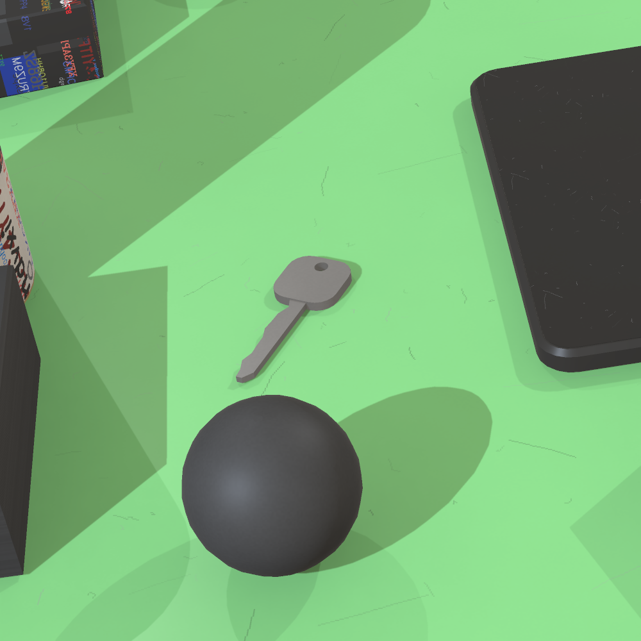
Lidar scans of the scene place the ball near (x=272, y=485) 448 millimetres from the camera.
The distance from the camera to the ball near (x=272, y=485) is 448 millimetres.
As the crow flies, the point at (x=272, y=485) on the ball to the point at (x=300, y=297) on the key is 115 millimetres.
